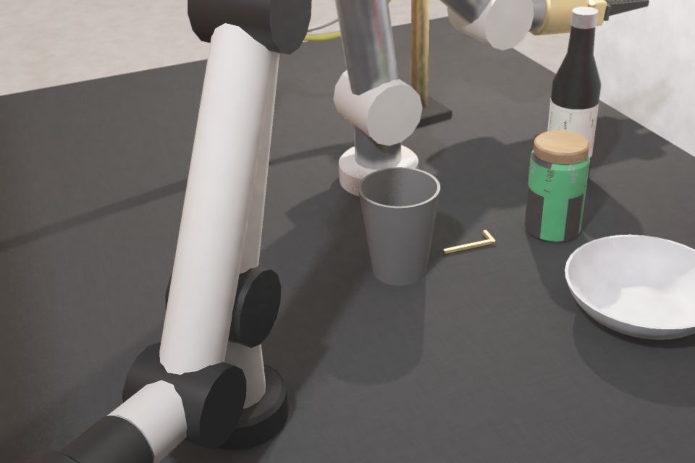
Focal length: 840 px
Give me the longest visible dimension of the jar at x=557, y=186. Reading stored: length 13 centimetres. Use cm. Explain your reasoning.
Actual size = 13.0 cm (given)
No estimate is needed, so the answer is 13.0 cm.
